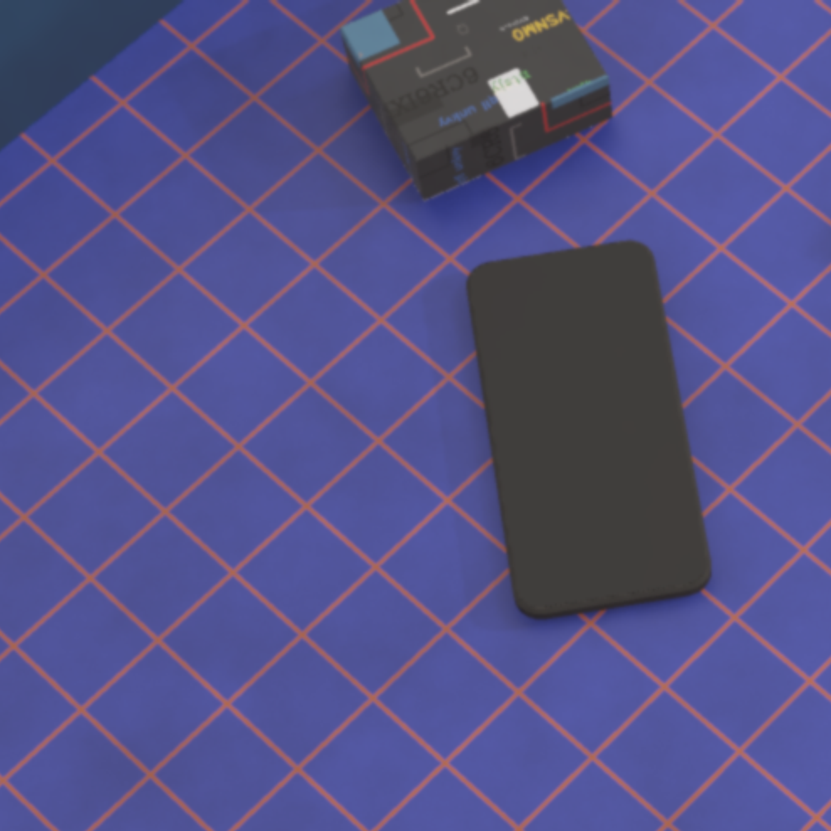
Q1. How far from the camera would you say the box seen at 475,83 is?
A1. approximately 1.111 meters

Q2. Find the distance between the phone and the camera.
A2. approximately 1.07 meters

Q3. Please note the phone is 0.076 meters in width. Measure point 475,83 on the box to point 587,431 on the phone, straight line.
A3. approximately 0.159 meters

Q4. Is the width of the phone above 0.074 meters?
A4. yes

